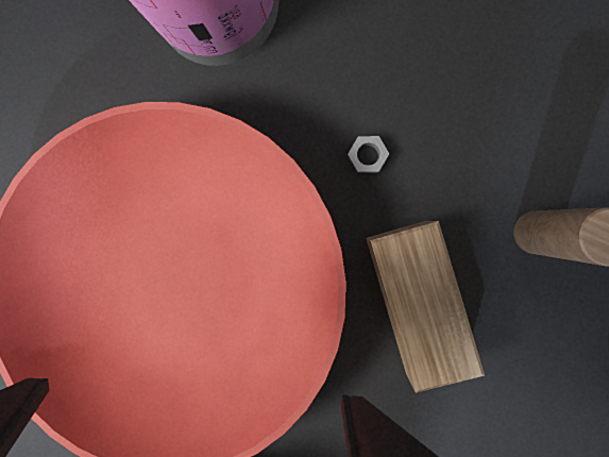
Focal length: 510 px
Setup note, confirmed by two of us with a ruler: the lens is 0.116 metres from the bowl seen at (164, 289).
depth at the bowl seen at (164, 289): 0.116 metres
